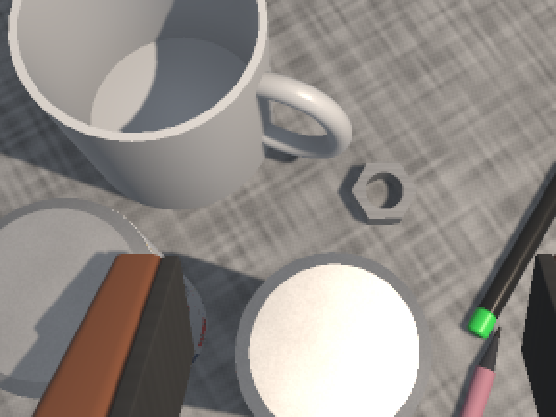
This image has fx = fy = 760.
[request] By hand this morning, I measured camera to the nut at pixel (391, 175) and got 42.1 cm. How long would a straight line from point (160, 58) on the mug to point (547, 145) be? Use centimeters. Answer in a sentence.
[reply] A straight line from point (160, 58) on the mug to point (547, 145) would be 23.4 cm long.
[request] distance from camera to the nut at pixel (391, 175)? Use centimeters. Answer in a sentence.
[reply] The nut at pixel (391, 175) is at a depth of 42.1 cm.
